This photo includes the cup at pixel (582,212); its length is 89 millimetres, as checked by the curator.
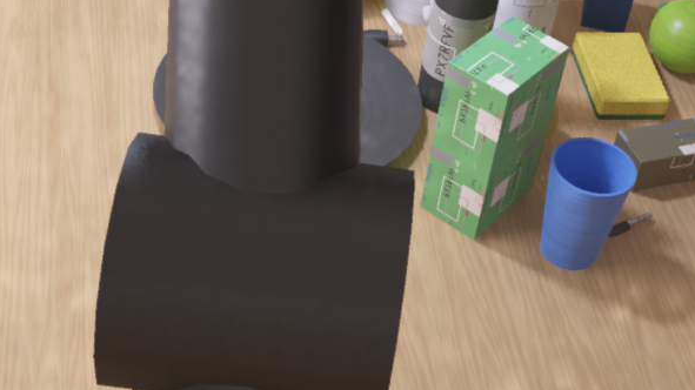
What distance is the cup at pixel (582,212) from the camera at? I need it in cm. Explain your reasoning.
Real span: about 8.9 cm (from the question)
Edge pixels: (580, 270), (596, 139)
Span in pixels = sqrt((596 - 580)^2 + (270 - 139)^2) = 132 px
Focal length: about 1440 px
Distance from the camera = focal length * real span / span in pixels = 1440 * 8.9 / 132 = 97.1 cm
